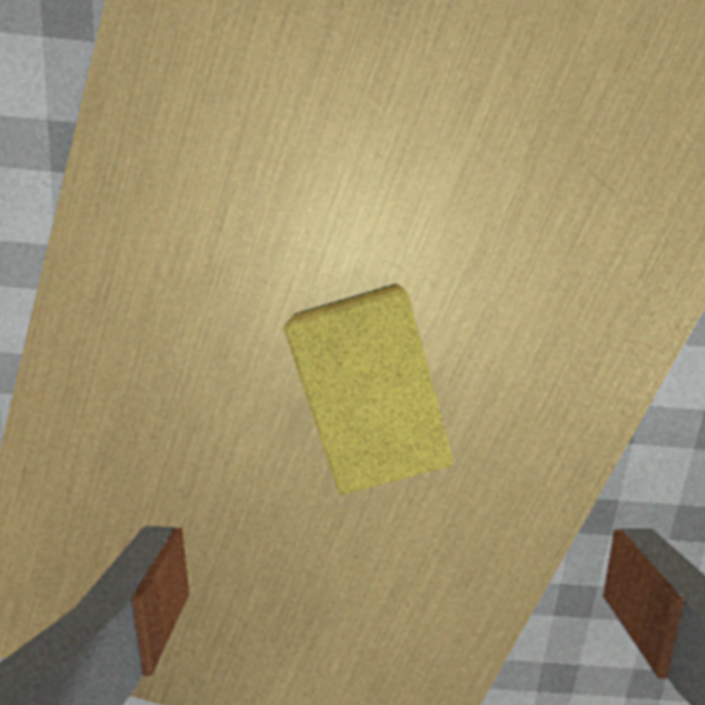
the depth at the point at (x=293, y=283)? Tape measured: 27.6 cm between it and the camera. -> 27.6 cm
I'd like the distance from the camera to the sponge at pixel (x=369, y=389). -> 25.1 cm
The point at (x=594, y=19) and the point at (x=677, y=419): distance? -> 25.1 cm
